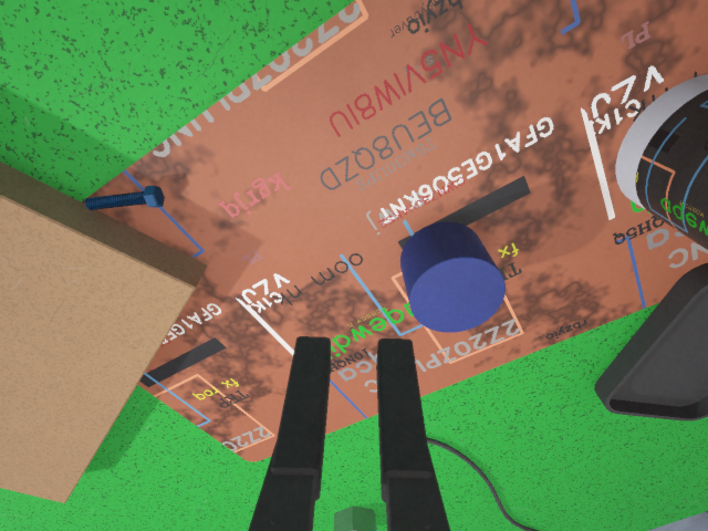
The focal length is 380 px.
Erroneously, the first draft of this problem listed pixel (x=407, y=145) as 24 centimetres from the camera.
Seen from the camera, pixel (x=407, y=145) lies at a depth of 17.4 centimetres.
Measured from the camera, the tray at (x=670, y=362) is 25.6 centimetres away.
